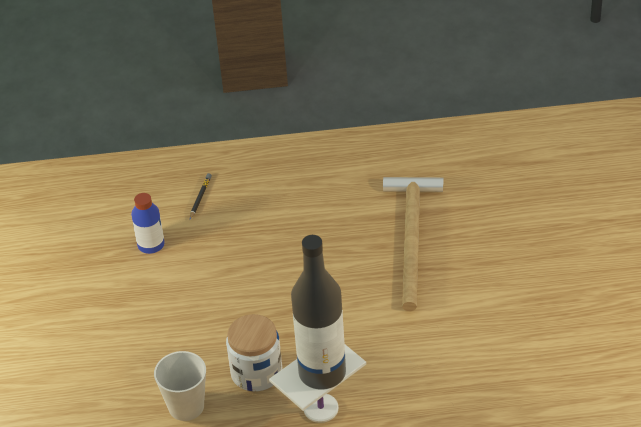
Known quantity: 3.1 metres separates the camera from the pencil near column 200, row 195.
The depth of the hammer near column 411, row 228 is 2.99 metres.
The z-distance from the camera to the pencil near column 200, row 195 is 3.1 metres.
